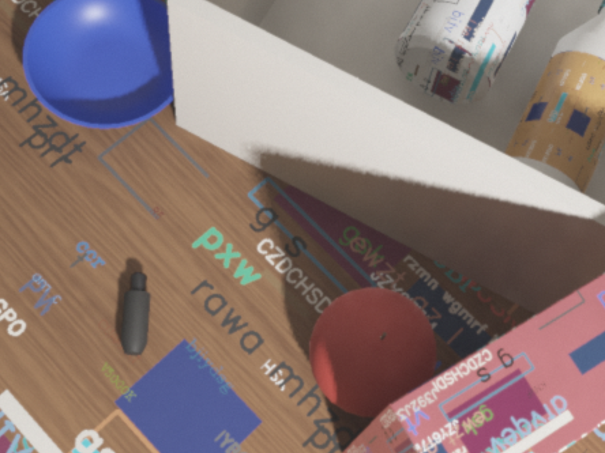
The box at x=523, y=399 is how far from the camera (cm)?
48.7cm

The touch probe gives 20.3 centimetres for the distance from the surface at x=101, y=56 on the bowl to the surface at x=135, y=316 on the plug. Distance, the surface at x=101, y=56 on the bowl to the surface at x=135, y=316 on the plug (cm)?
20.3cm

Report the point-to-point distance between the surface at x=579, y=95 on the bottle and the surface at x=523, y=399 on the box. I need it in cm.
28.4cm

